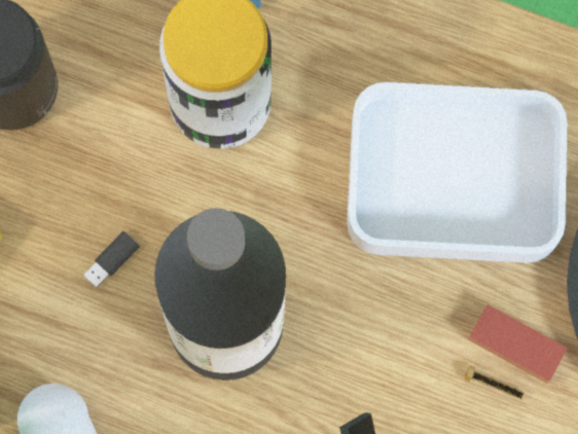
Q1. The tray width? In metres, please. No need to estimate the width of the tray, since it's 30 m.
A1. About 0.14 m, going by the photo. Is 30 m a typo?

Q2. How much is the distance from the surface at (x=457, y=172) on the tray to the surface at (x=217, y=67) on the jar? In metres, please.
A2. 0.22 m

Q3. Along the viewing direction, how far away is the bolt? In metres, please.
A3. 1.34 m

